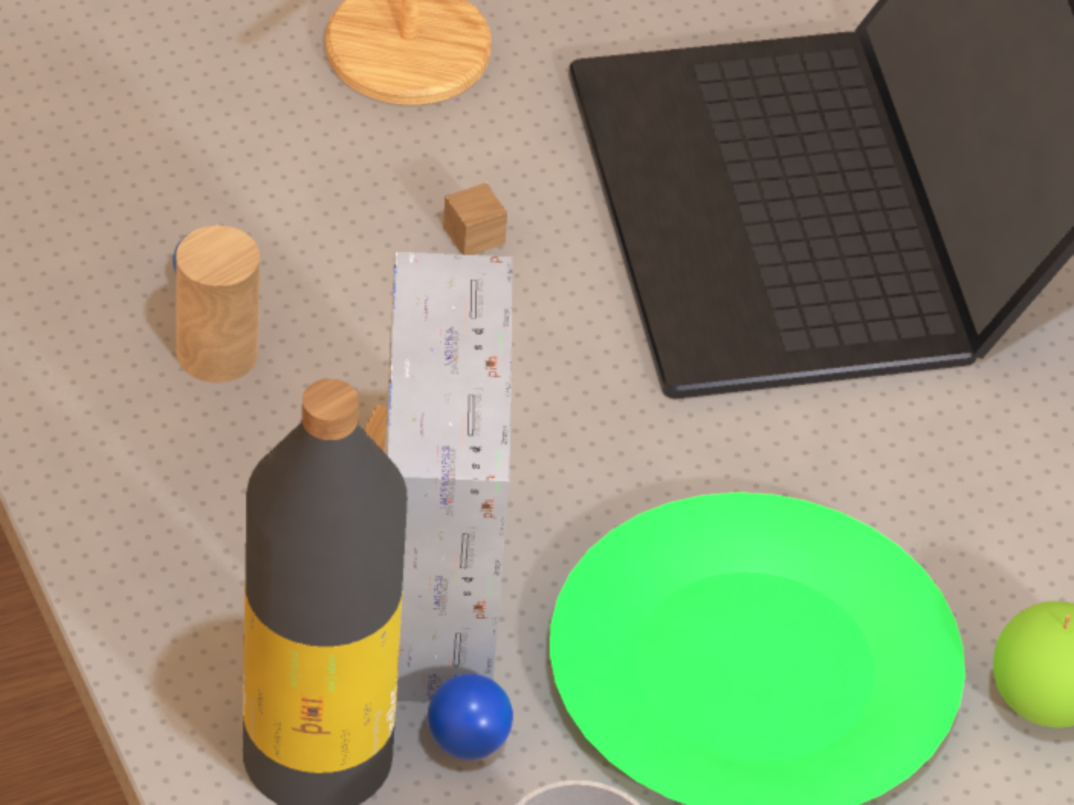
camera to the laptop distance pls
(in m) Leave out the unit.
2.9
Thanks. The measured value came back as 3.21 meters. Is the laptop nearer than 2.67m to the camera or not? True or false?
false
